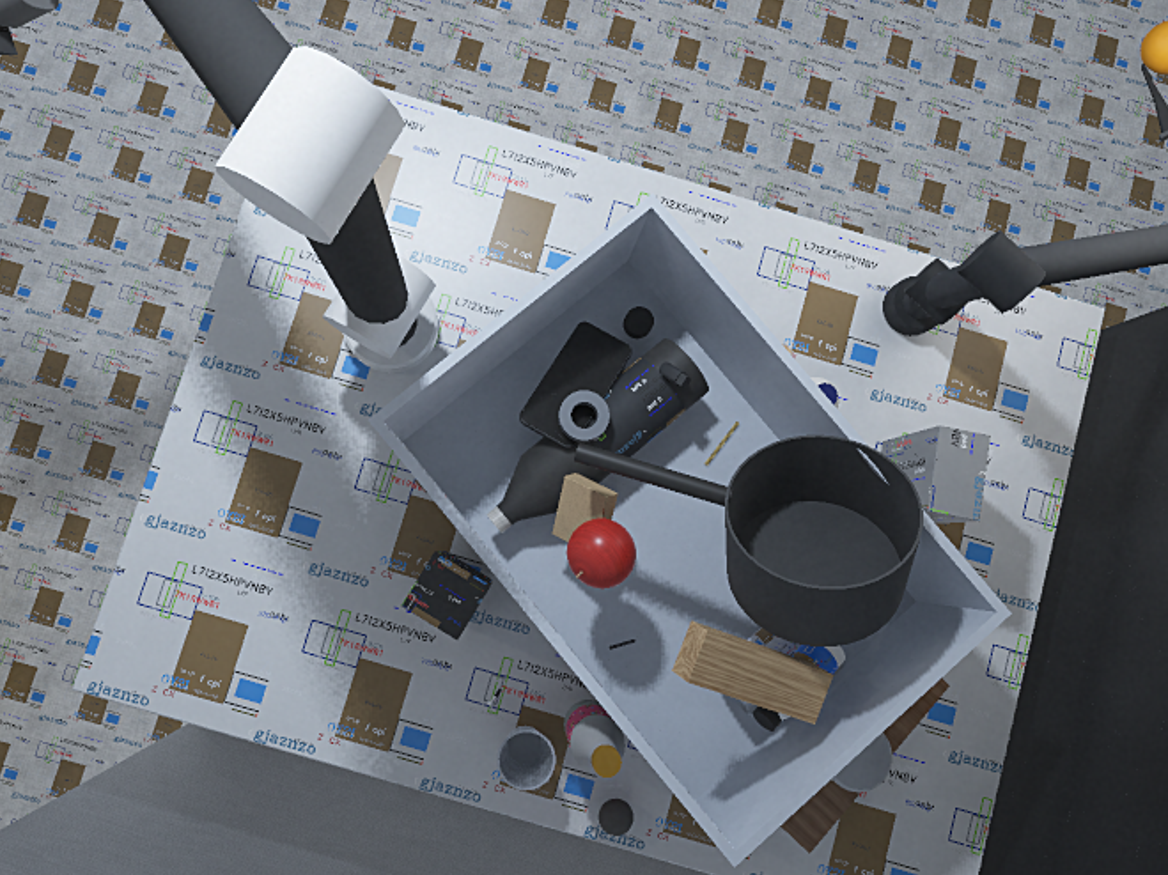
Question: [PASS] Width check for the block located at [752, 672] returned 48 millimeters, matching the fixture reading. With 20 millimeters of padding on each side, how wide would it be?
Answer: It works out to 88 millimeters.

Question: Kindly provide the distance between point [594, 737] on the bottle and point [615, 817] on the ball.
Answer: It comes to 145 millimeters.

